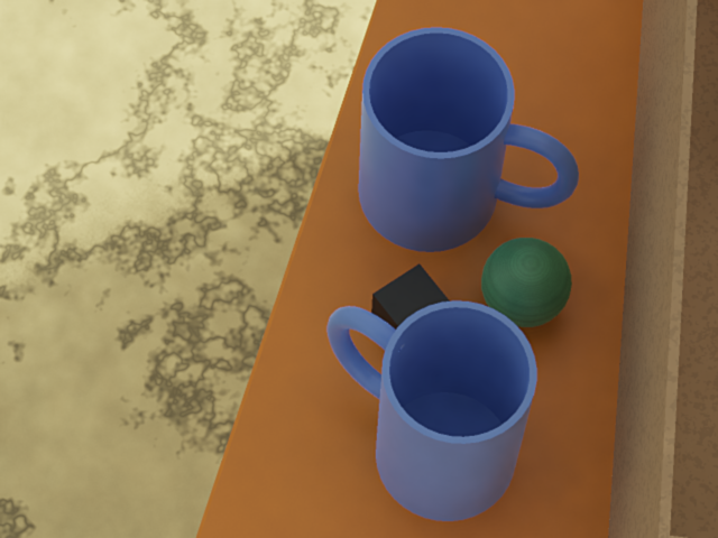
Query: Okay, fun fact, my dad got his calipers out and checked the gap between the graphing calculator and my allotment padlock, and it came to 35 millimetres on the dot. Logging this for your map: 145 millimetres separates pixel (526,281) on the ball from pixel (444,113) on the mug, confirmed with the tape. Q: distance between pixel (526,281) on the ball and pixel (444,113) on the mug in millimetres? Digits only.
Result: 145
